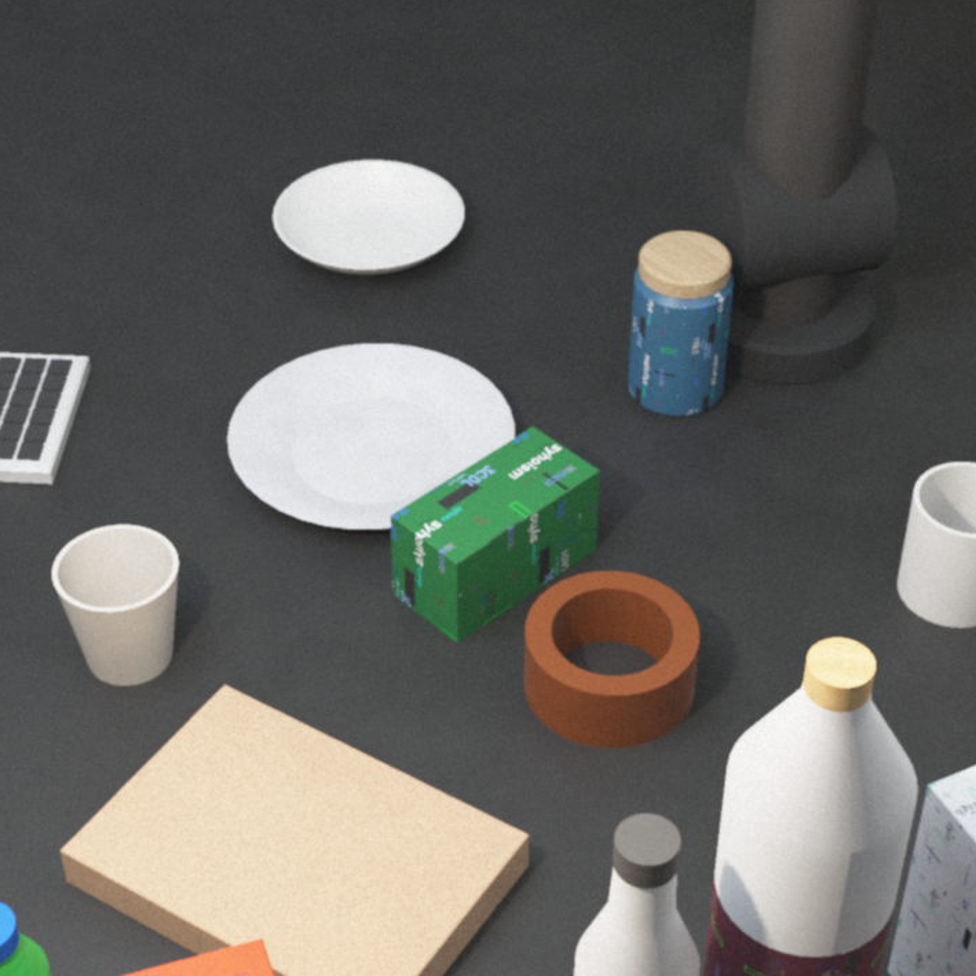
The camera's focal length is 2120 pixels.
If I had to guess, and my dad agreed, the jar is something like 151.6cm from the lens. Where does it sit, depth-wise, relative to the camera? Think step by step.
Physical size ≈ 13.1 cm
Opposite edges: (671, 414), (688, 232)
Apparent size = √((688 − 671)² + (414 − 232)²) = 183 px
Depth = focal length × physical size / apparent size = 2120 × 13.1 / 183 = 151.8 cm
